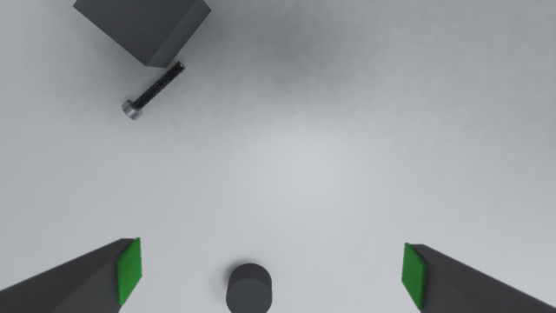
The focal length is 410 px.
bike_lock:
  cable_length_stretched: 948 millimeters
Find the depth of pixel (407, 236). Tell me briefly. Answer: About 343 millimeters.
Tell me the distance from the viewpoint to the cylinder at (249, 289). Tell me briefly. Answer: Roughly 320 millimeters.
